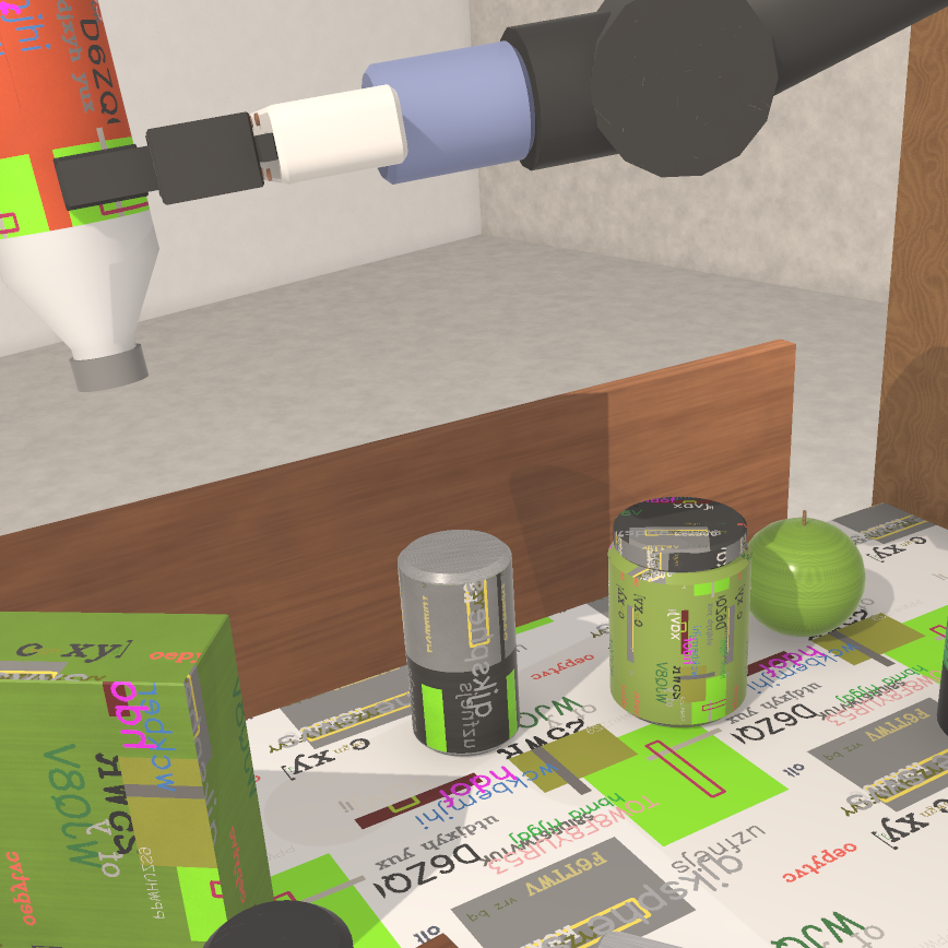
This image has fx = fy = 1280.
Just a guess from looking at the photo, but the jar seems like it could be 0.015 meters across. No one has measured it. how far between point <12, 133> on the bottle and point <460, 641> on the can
0.362 meters
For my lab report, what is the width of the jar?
0.081 meters
